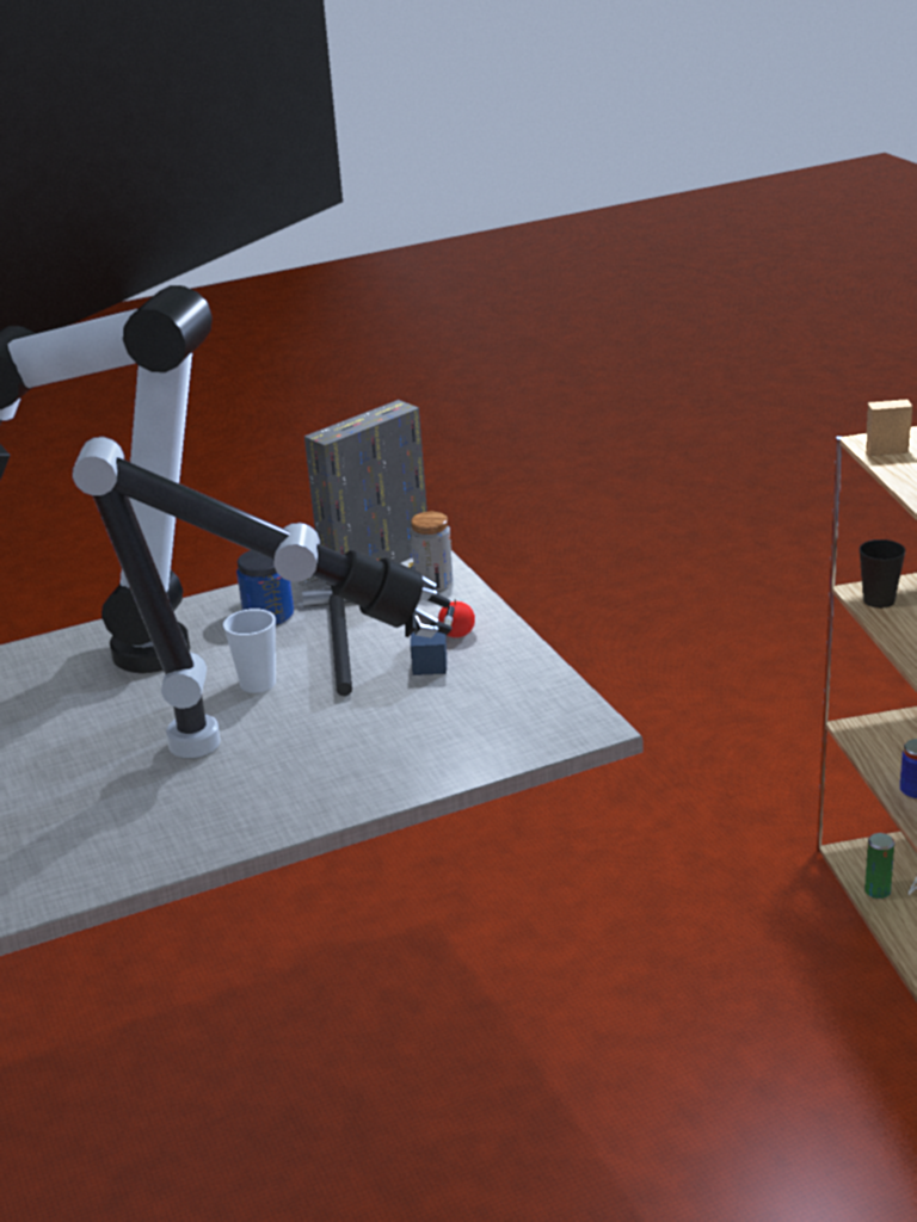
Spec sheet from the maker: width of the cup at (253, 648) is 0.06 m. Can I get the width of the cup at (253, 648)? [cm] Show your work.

Physical size ≈ 6.0 cm (given)
Answer: 6.0 cm
